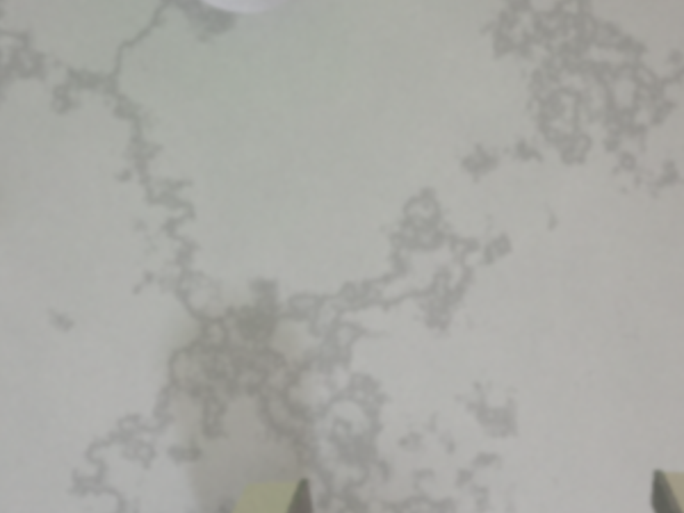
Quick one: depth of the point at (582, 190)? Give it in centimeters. ~40 cm.
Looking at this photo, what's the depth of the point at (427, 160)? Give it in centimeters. ~41.3 cm.
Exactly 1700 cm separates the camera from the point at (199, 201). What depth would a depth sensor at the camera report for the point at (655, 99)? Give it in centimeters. ~40.4 cm.
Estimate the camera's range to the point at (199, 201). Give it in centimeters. I think there's been a mix-up: it looks like 42.3 cm, not 1700 cm.
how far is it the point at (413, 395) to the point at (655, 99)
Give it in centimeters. ~24.5 cm.
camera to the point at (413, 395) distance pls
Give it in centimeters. ~39.2 cm.
